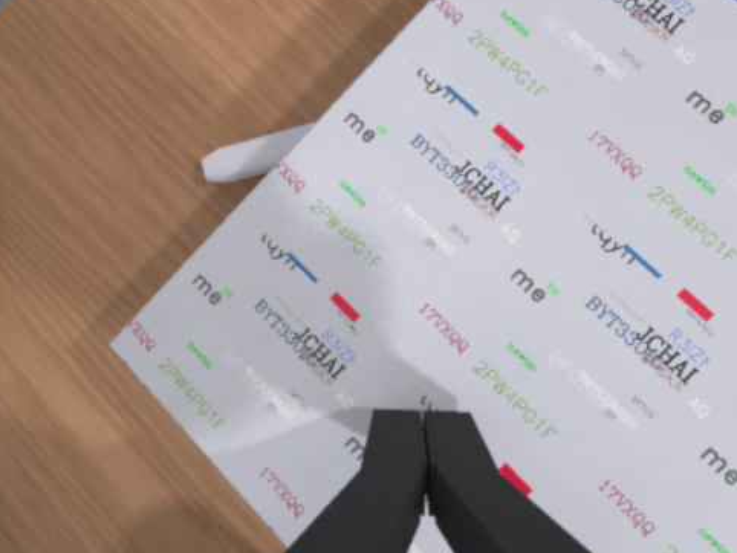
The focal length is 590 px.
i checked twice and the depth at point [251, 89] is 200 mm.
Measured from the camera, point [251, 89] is 200 mm away.
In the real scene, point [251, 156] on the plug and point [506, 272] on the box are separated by 93 mm, point to point.
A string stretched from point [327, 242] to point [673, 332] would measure 84 mm.
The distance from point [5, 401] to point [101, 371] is 38 mm.
